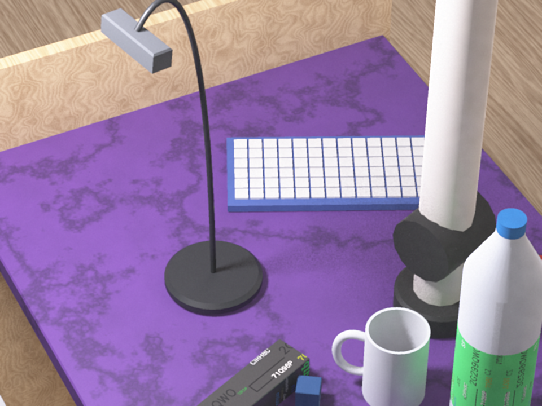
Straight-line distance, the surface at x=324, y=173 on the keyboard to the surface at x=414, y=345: 0.35 metres.
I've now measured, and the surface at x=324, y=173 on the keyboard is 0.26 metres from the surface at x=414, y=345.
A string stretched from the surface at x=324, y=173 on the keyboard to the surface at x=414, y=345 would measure 0.26 metres.
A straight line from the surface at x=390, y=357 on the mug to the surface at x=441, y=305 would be 0.12 metres long.
